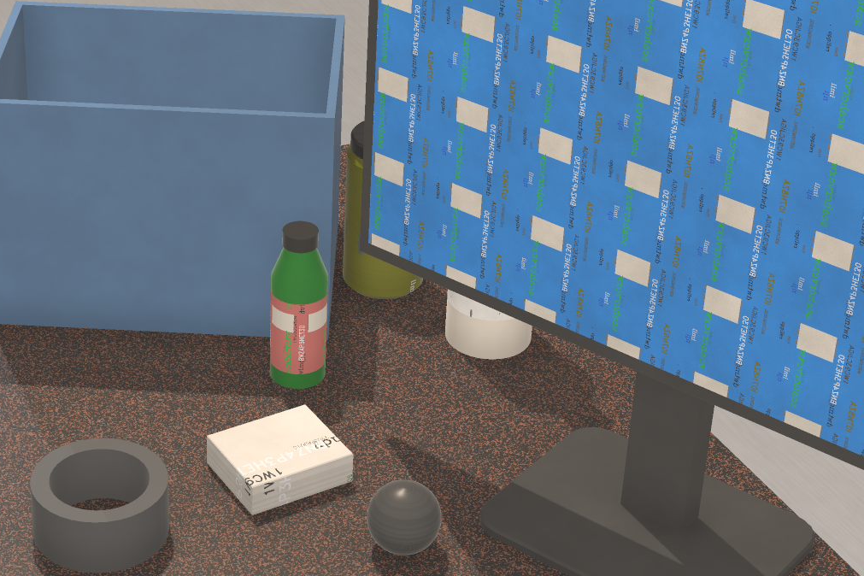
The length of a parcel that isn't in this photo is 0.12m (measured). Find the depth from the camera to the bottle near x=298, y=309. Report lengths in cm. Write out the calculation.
Real size ≈ 4.6 cm
Edge pixels: (271, 304), (327, 305)
Size in the image = sqrt((327 - 271)^2 + (305 - 304)^2) = 56 px
Focal length ≈ 2120 px
Depth = focal length * real size / size in the image = 2120 * 4.6 / 56 = 174.1 cm
